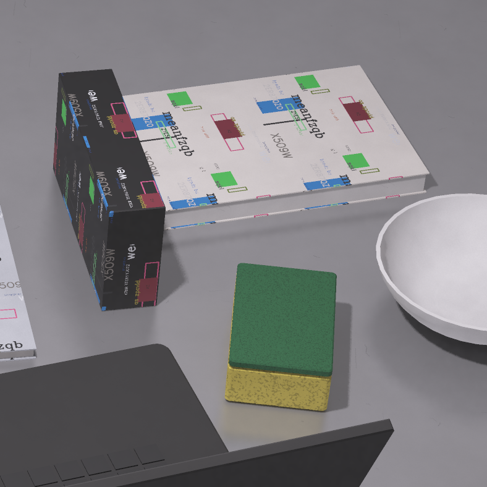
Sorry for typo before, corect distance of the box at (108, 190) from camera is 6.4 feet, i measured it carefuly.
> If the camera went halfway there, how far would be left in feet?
3.2 feet.
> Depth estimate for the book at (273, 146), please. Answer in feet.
Approximately 7 feet.
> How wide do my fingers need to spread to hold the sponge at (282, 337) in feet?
Approximately 0.2 feet.
